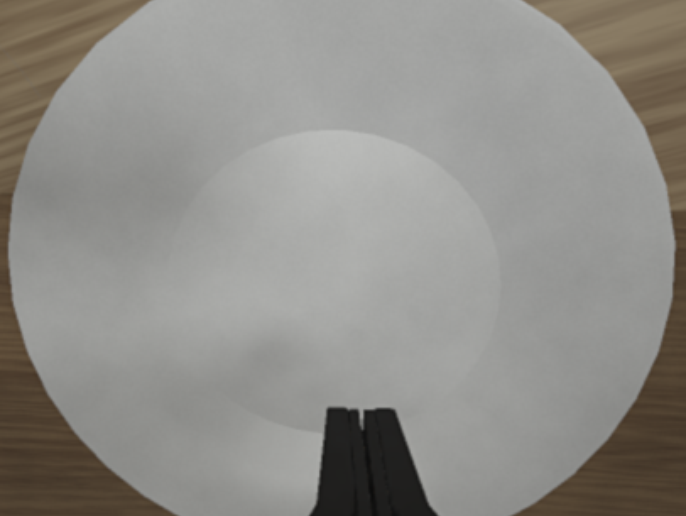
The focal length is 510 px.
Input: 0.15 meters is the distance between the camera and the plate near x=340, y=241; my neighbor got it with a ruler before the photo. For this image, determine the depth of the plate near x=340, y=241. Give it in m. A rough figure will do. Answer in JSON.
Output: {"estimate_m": 0.15}
